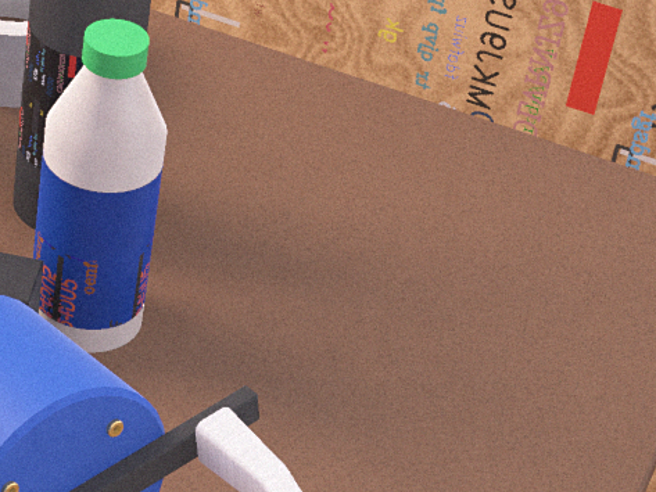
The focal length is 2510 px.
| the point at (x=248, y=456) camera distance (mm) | 658 |
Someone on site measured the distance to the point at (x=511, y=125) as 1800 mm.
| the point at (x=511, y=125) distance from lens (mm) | 1800 |
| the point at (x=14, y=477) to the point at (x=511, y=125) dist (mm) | 1176 |
